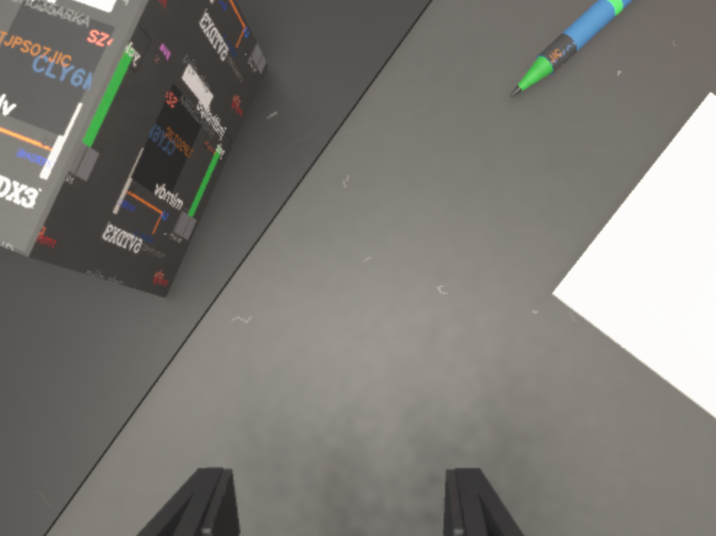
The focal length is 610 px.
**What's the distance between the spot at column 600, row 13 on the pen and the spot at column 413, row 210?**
around 9.1 centimetres

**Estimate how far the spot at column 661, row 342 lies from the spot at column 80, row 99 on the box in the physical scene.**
around 17.9 centimetres

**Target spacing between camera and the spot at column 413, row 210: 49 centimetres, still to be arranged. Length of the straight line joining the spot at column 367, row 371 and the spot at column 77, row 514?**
around 10.7 centimetres

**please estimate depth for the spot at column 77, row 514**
around 20.4 centimetres

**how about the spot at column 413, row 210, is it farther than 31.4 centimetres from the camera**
no

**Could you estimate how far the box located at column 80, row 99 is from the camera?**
around 14.3 centimetres

